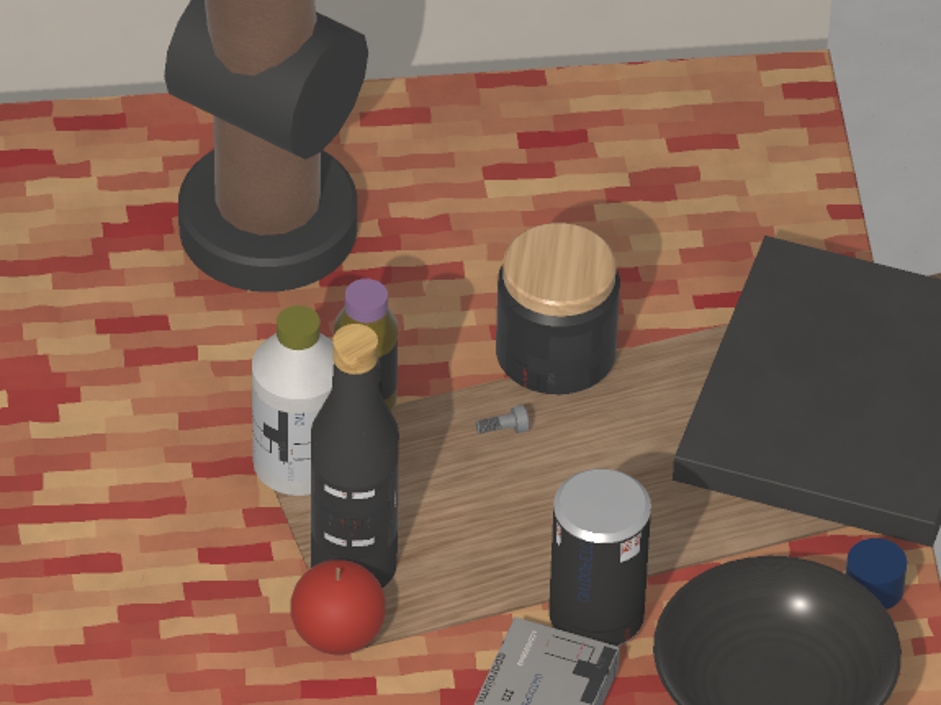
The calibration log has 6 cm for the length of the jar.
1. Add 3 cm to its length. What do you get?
9 cm
